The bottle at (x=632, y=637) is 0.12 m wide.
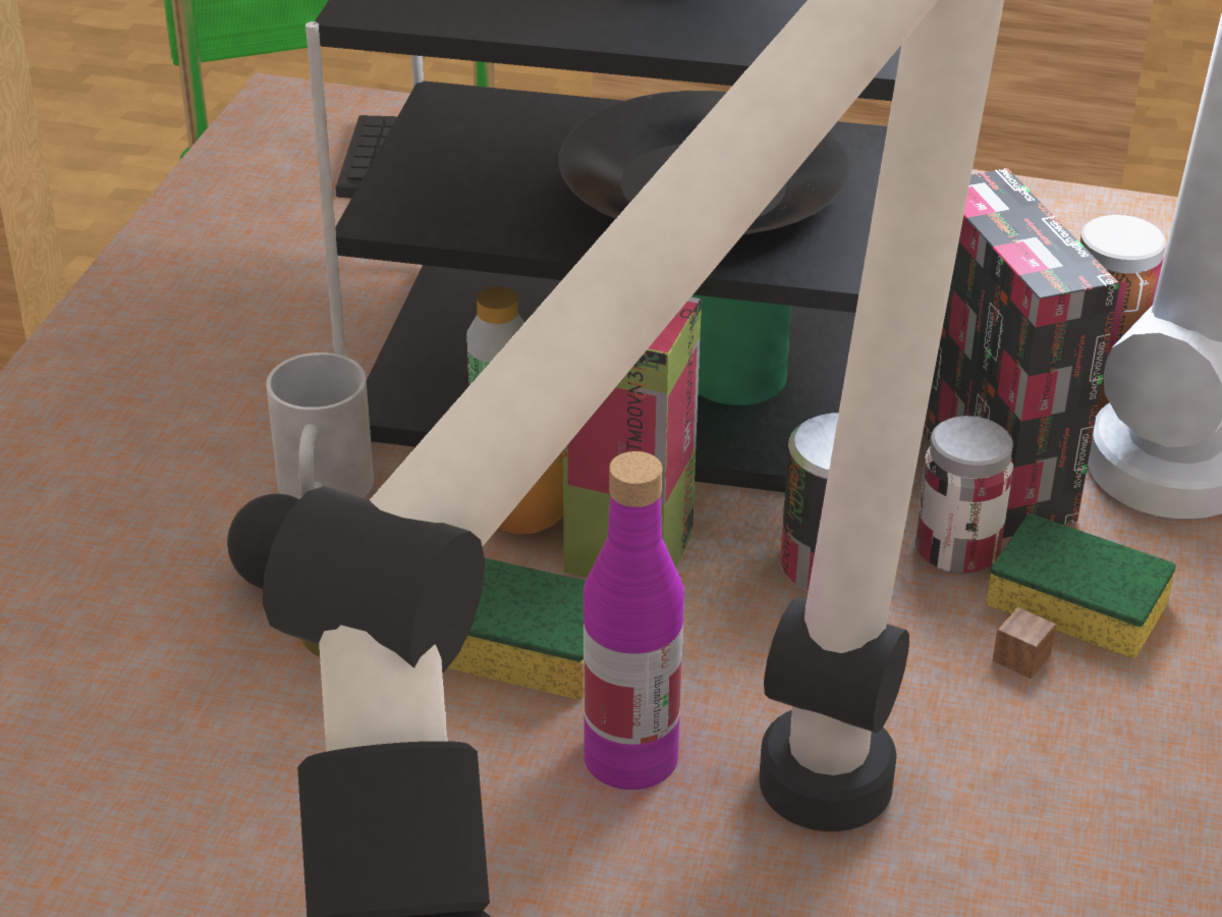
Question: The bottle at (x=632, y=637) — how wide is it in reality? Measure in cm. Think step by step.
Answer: True span = 12.0 cm, as given
There's nothing to calculate: the width is 12.0 cm.
